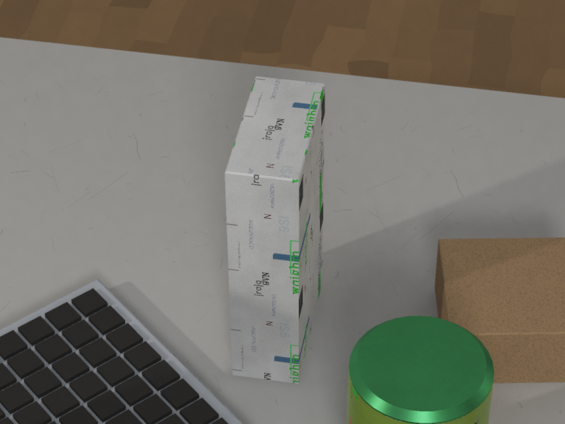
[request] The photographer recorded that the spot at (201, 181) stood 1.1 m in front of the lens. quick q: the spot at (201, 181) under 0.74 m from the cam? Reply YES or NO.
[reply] NO
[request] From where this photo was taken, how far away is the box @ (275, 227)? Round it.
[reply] The camera is 0.88 m from the box @ (275, 227).
